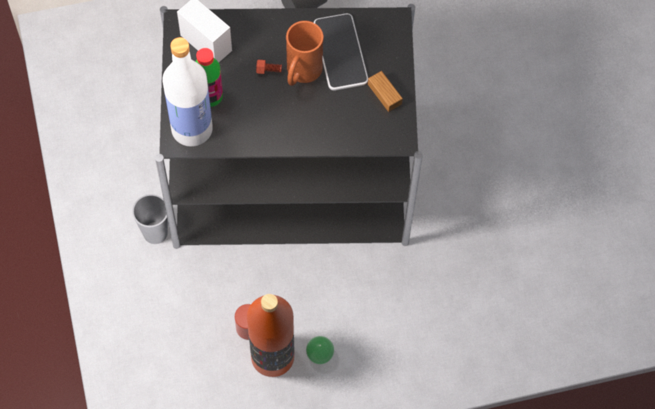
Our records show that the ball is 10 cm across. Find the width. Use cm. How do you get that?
Physical size ≈ 10.0 cm (as stated)
So the width is 10.0 cm.
